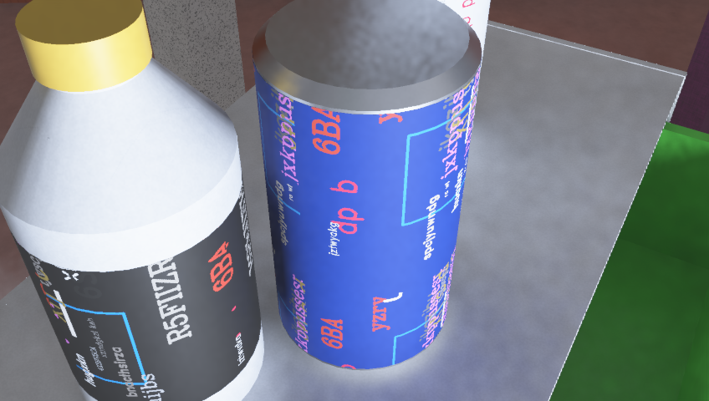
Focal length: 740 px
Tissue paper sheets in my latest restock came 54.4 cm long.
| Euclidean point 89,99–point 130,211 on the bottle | 2.9 cm |
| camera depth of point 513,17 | 281.1 cm |
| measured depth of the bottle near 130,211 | 18.6 cm |
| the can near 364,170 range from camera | 20.2 cm |
